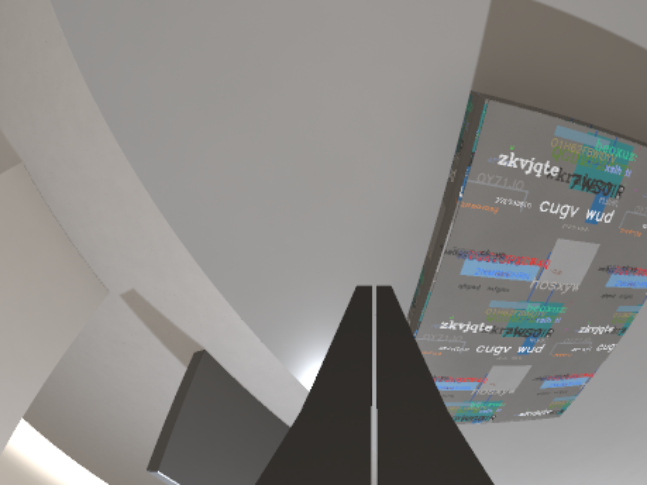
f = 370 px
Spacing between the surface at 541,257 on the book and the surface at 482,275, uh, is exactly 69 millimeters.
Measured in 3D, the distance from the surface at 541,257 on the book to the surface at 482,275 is 69 millimeters.
